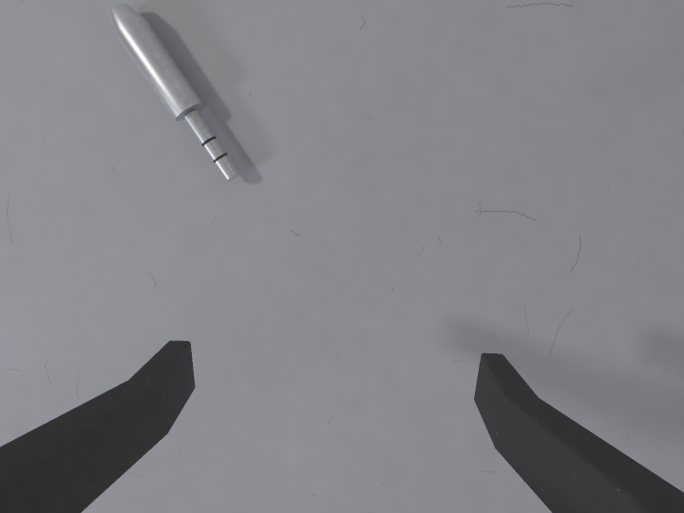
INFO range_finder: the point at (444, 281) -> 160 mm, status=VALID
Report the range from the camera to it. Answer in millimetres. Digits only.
160

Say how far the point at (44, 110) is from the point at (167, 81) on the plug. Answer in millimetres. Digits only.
56

